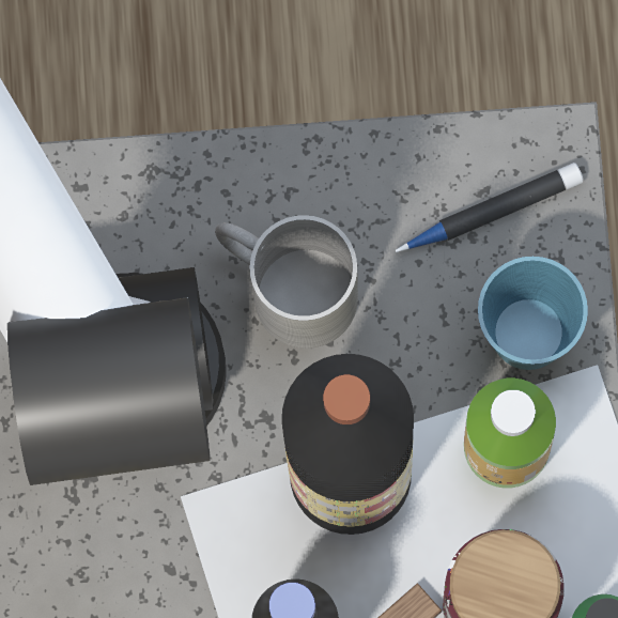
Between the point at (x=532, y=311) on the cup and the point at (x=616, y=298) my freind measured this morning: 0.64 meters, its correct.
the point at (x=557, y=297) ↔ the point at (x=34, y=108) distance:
0.84 meters
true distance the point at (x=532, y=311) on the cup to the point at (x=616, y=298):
0.64 meters
